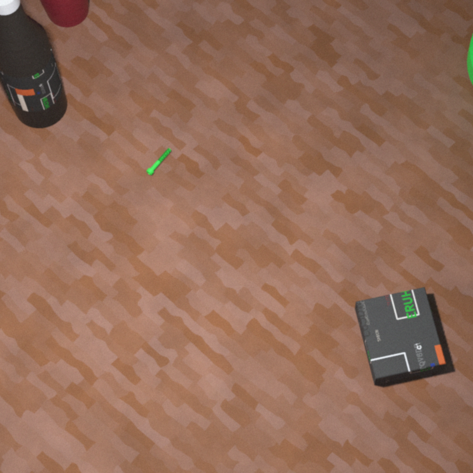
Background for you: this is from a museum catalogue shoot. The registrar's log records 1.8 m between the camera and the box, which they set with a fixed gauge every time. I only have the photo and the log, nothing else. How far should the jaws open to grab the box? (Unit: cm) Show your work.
Distance from the camera = 180.0 cm, as given
Edge pixels: (364, 344), (435, 326)
Size in pixels = sqrt((435 - 364)**2 + (344 - 326)**2) = 73 px
Focal length ~ 1360 px
Physical size = distance from the camera * size in pixels / focal length = 180.0 * 73 / 1360 = 9.7 cm
